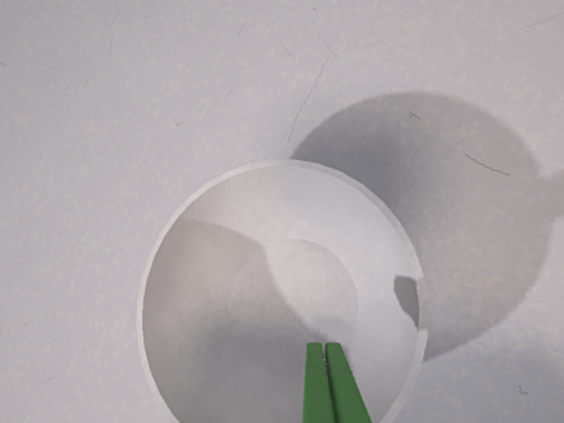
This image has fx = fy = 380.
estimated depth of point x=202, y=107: 23.5 centimeters.
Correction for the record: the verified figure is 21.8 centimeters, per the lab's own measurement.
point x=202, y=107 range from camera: 21.8 centimeters.
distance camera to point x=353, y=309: 15.9 centimeters.
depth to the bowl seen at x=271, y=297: 17.3 centimeters.
